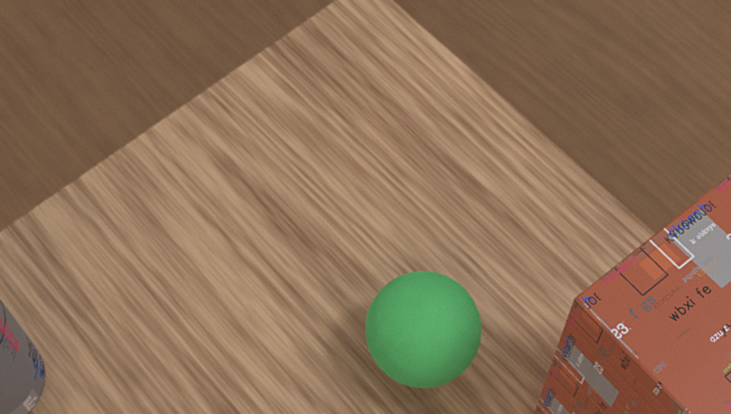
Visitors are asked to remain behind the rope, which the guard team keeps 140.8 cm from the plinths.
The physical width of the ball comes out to 5.5 cm.
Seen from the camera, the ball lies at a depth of 52.5 cm.
